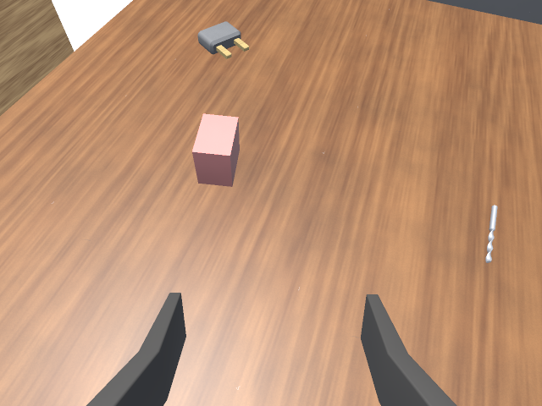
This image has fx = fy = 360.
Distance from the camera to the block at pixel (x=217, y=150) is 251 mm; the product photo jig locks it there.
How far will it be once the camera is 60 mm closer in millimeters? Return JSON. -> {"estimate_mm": 191}
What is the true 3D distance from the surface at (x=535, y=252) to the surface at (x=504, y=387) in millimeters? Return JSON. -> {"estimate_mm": 102}
